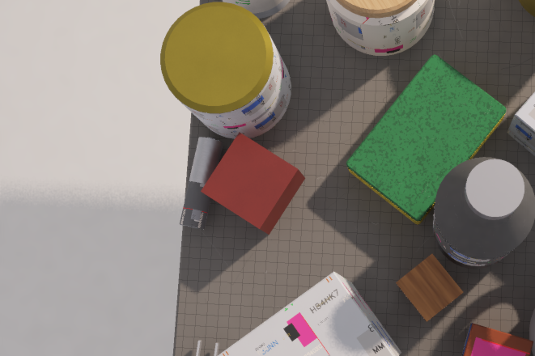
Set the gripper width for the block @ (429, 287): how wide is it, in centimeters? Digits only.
3.2
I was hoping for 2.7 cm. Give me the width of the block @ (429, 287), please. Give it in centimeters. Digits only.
3.2
